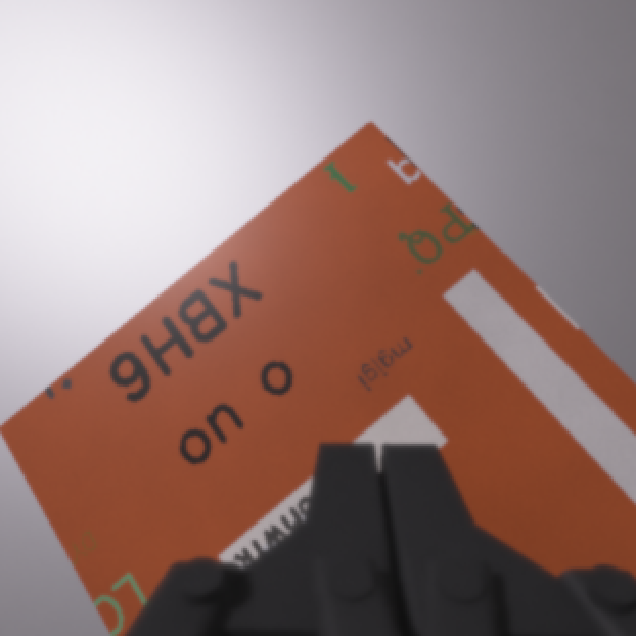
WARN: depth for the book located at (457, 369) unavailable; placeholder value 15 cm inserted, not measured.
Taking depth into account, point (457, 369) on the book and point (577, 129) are 9 cm apart.
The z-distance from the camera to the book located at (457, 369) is 17 cm.
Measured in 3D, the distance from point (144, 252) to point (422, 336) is 10 cm.
